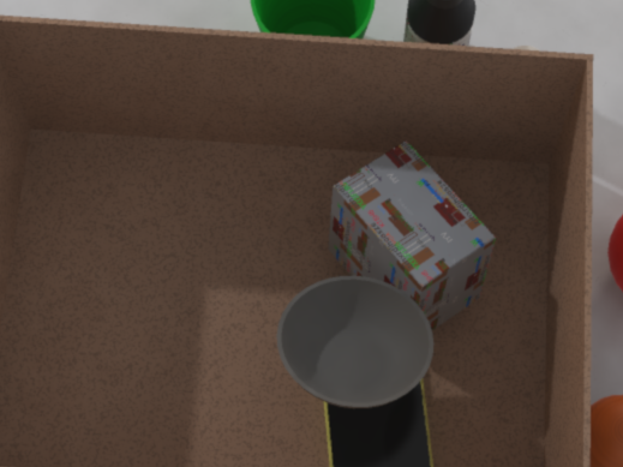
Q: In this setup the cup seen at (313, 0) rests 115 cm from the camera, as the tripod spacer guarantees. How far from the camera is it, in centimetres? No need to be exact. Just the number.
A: 115
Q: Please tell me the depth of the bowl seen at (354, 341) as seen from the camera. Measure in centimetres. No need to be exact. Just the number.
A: 102
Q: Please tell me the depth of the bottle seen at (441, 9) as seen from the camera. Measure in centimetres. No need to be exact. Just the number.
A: 106
